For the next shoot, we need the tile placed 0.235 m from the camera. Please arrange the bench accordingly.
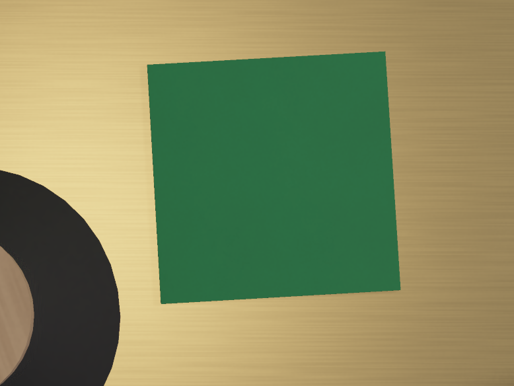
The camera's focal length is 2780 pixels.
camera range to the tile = 0.69 m
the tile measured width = 0.059 m
